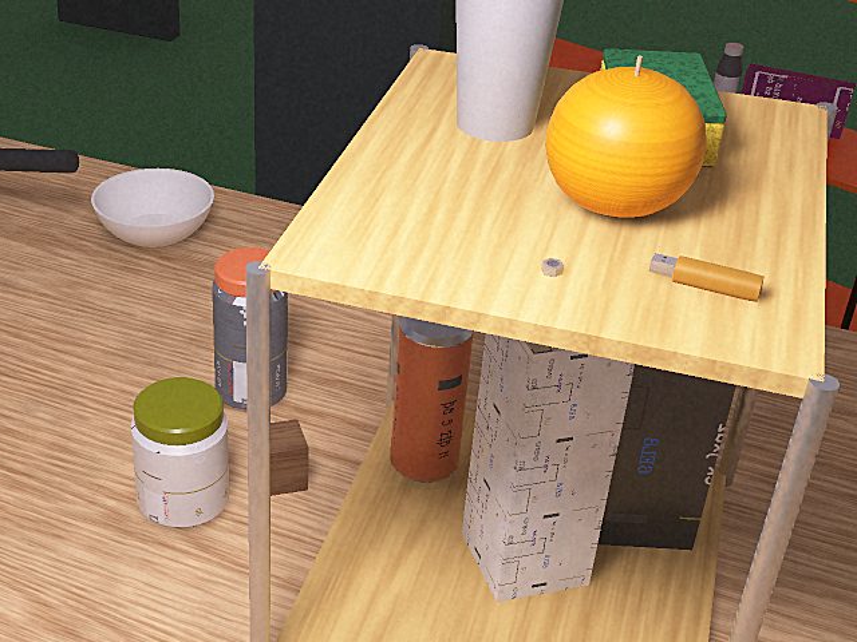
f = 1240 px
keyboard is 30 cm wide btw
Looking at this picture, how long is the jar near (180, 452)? 10.8 cm
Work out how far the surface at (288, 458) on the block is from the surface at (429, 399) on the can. 11.7 cm
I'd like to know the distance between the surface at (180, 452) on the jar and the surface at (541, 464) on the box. 25.2 cm
